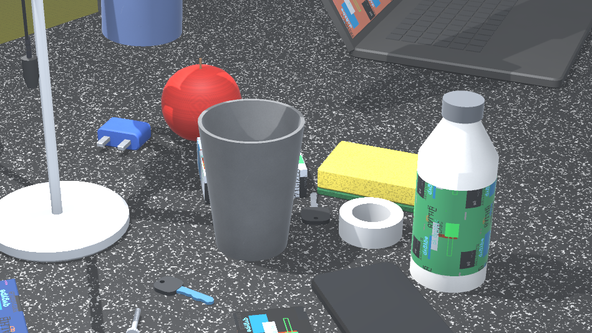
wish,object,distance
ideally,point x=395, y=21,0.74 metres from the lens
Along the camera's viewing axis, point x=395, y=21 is 1.37 metres out.
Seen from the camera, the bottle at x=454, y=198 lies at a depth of 0.83 metres.
